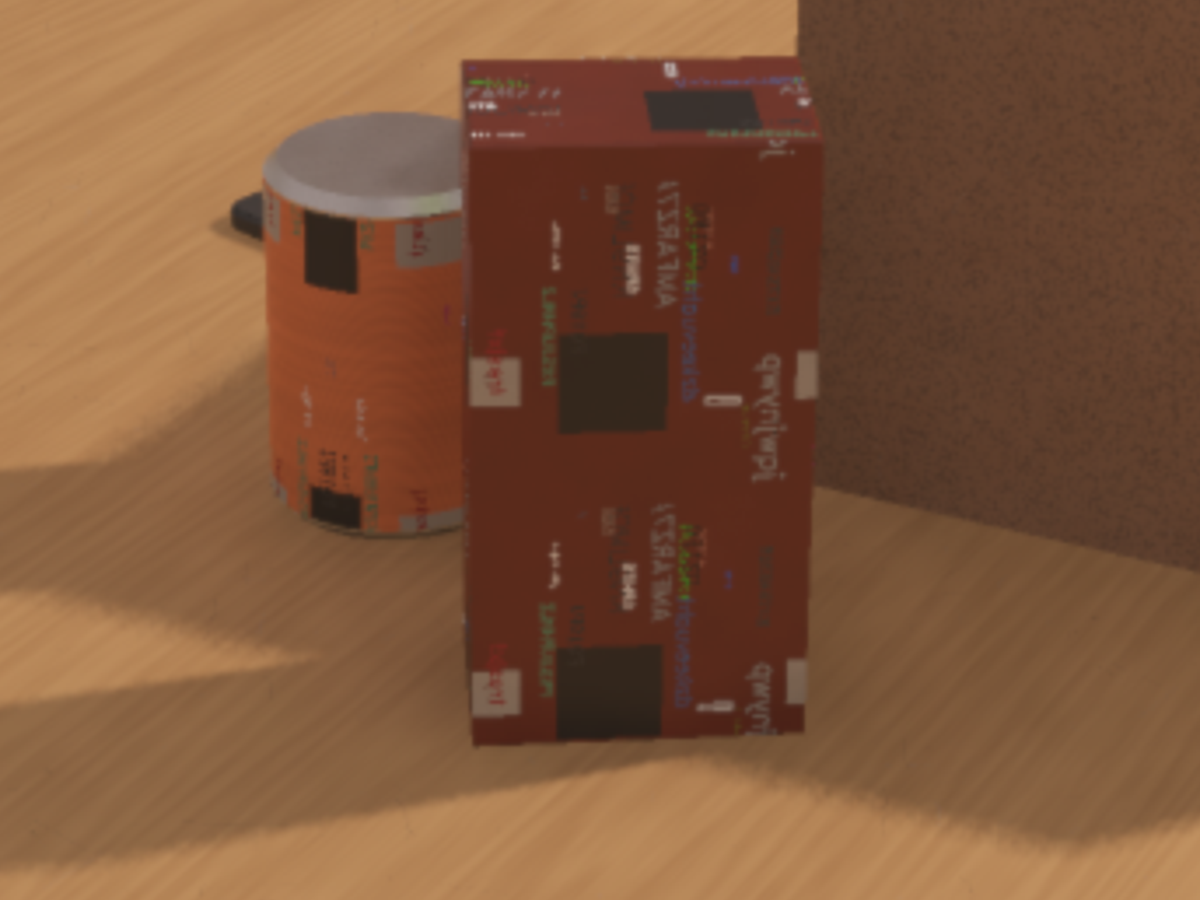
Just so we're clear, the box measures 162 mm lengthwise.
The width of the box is 80 mm.
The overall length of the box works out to 162 mm.
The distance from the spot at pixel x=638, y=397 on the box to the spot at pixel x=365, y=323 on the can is 123 mm.
